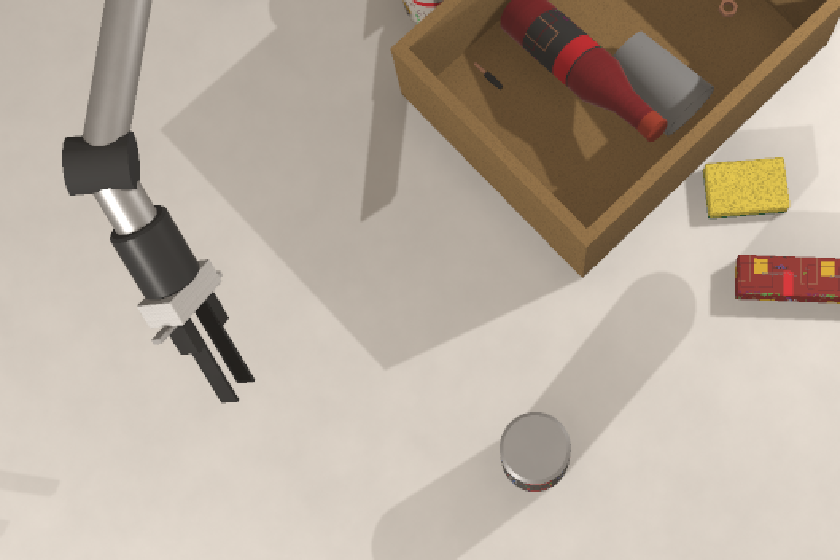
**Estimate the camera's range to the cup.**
Approximately 2.01 m.

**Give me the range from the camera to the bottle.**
Approximately 1.99 m.

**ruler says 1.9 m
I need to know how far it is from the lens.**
1.9 m.

